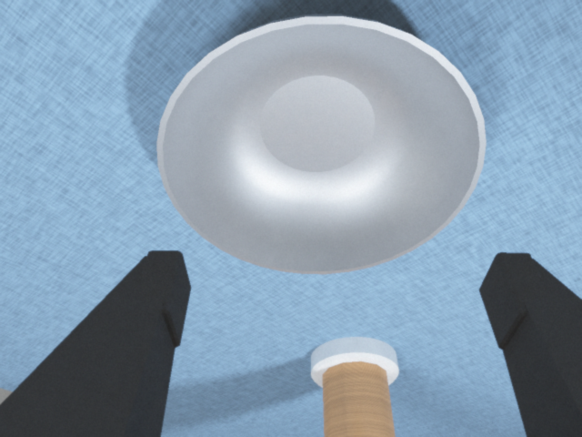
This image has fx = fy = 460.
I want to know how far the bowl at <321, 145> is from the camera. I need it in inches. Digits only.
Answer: 11.2
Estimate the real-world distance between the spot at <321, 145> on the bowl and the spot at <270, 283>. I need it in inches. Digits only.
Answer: 6.1
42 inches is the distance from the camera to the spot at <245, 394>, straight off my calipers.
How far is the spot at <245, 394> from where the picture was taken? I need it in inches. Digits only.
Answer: 42
